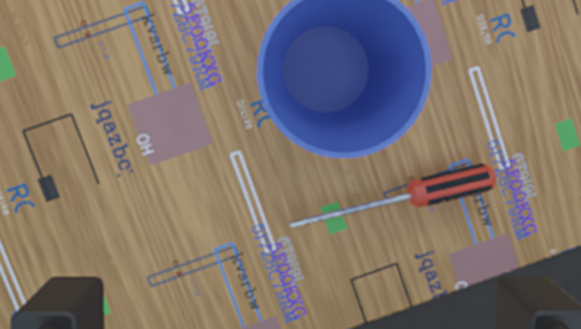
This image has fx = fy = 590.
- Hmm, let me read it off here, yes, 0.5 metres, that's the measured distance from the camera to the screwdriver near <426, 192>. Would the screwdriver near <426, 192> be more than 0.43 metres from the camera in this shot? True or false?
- true
